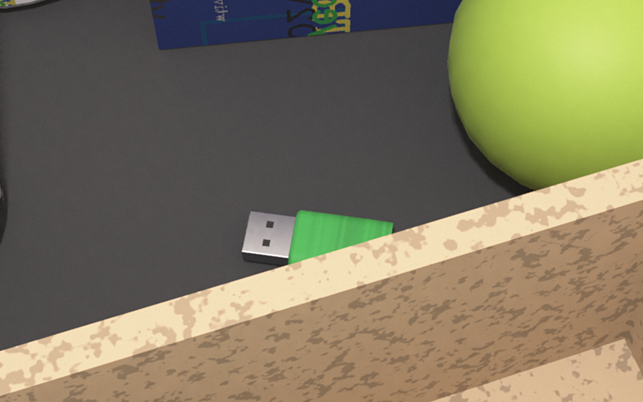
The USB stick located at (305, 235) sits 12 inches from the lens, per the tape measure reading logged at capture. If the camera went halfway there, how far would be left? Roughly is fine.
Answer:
6 inches.
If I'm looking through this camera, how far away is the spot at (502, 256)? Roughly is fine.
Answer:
9 inches.
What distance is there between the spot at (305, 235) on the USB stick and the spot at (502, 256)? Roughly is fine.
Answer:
3 inches.
